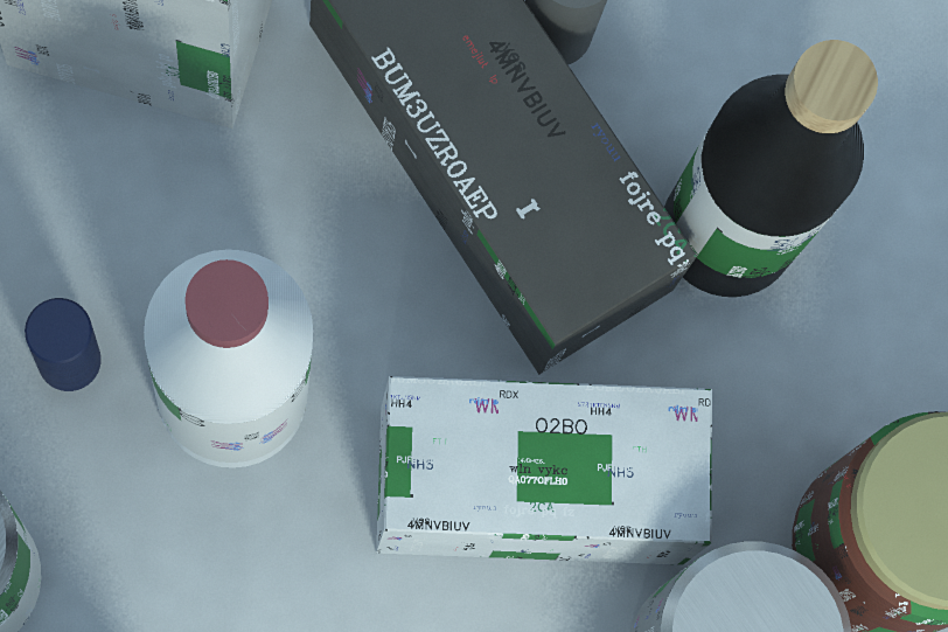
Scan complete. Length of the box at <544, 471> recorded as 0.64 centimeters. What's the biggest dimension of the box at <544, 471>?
About 13.2 centimeters, going by the photo. Is 0.64 centimeters a typo?
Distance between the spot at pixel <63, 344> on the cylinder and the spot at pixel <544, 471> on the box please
Approx. 20 centimeters
